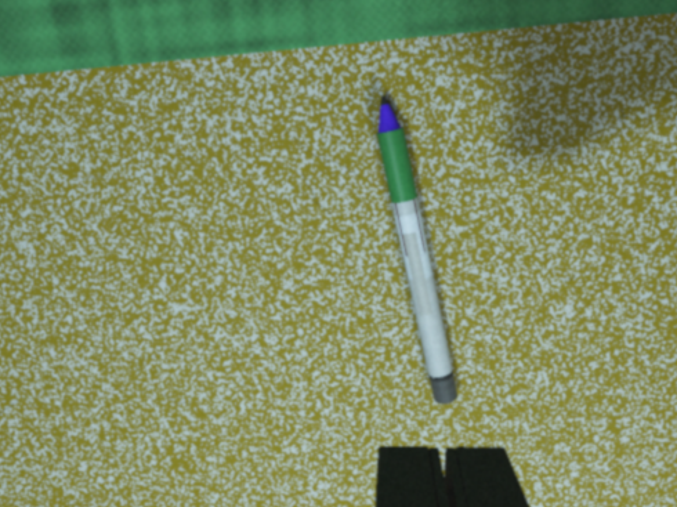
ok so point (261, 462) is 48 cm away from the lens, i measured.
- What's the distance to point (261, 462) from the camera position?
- 48 cm
